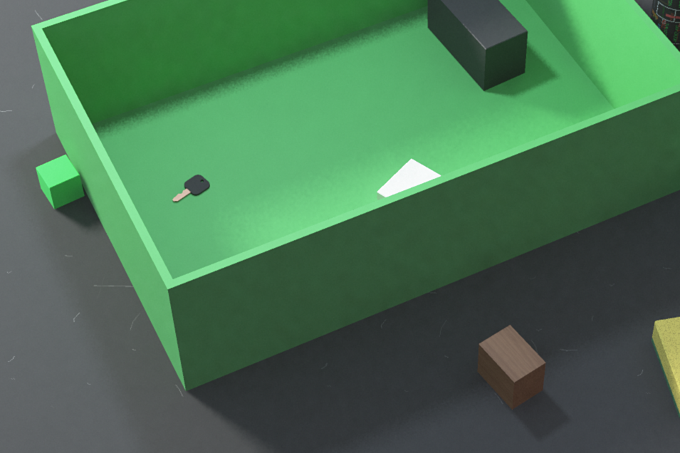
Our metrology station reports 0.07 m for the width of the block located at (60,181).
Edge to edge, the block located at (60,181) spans 0.07 m.
